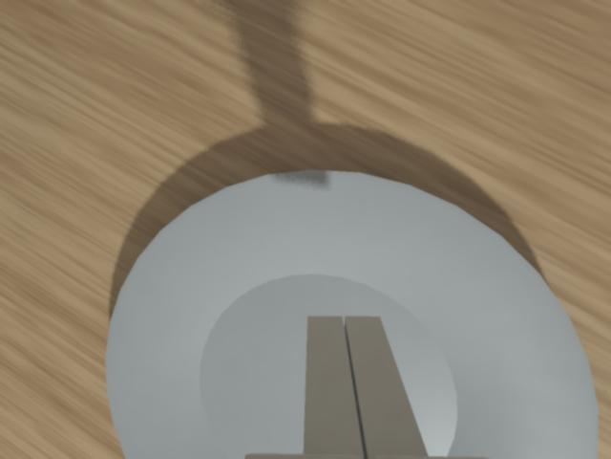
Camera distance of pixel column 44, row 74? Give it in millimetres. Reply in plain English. In camera coordinates, pixel column 44, row 74 has a depth of 183 mm.
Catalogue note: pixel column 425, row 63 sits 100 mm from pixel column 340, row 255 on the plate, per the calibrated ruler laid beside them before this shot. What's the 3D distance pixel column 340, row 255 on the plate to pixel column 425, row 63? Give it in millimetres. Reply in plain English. A string stretched from pixel column 340, row 255 on the plate to pixel column 425, row 63 would measure 100 mm.
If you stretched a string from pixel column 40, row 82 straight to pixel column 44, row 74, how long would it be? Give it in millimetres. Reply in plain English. The direct distance between pixel column 40, row 82 and pixel column 44, row 74 works out to 6 mm.
